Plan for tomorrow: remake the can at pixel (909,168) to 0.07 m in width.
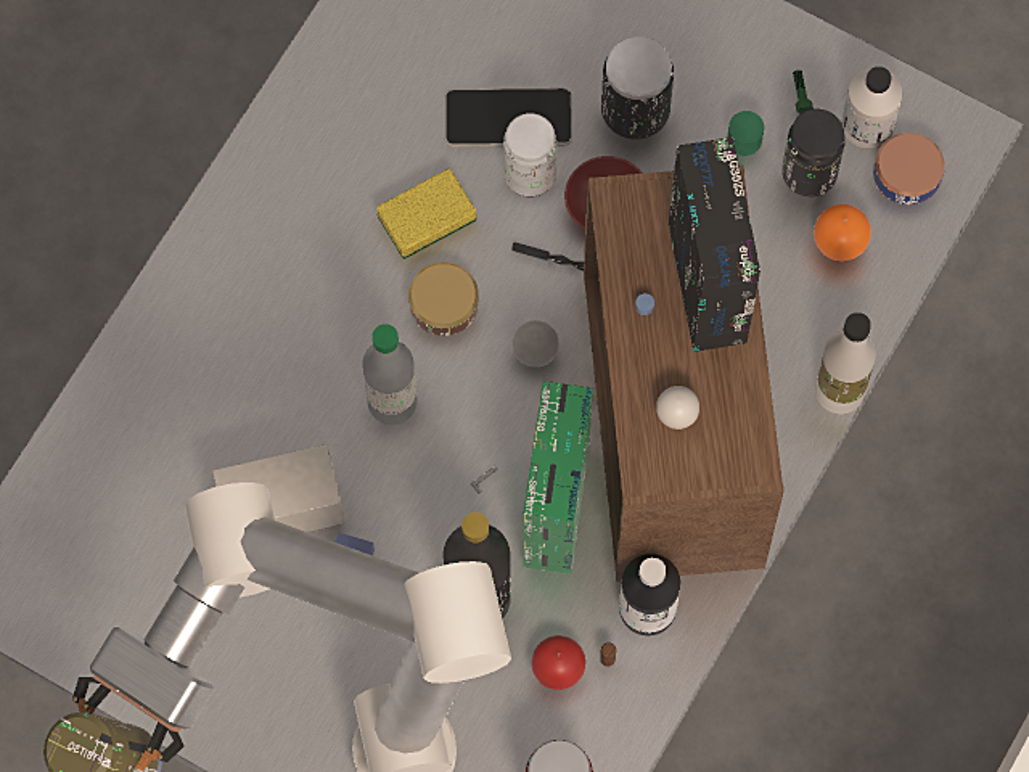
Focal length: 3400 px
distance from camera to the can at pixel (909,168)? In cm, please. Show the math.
True size ≈ 8.2 cm
Opposite edges: (875, 160), (940, 176)
Size in the image = √((940 − 875)² + (176 − 160)²) = 67 px
Distance from the camera = focal length × true size / size in the image = 3400 × 8.2 / 67 = 416.1 cm
